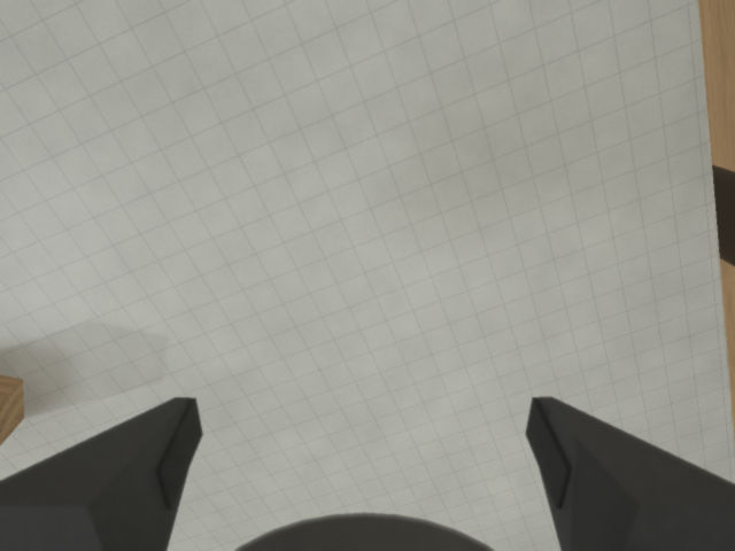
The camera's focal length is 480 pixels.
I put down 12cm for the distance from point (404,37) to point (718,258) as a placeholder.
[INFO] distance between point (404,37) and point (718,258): 16cm
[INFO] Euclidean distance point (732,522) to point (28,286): 23.4cm
